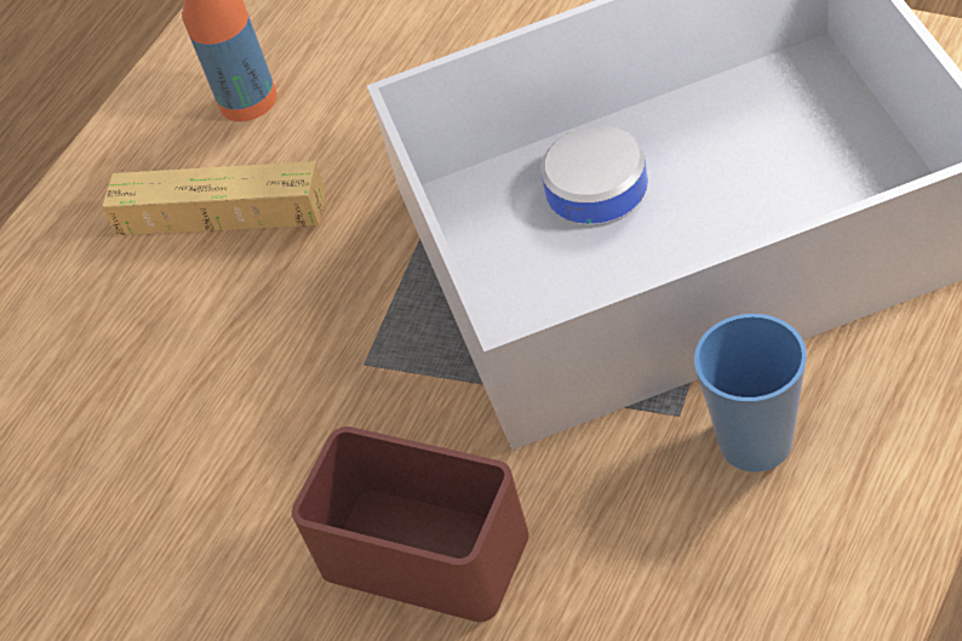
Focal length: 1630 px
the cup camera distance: 115.4 centimeters
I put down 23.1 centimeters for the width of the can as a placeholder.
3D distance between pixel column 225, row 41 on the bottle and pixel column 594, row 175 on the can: 35.2 centimeters
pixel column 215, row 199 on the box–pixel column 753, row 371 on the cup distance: 49.5 centimeters
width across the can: 8.2 centimeters
